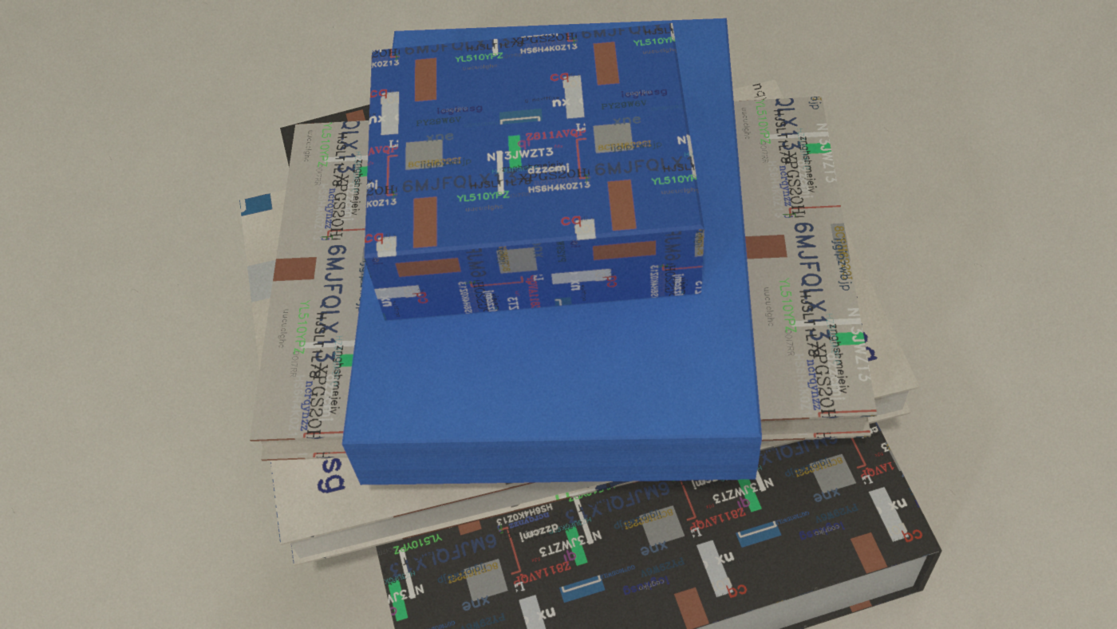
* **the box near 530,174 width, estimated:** 8.6 cm
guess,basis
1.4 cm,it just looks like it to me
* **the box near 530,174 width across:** 8.6 cm
